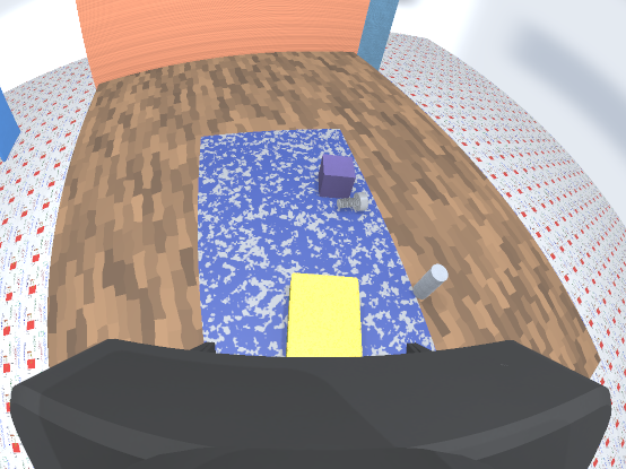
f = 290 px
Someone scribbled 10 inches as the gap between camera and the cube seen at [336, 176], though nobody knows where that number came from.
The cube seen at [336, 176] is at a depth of 13 inches.
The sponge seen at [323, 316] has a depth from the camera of 10 inches.
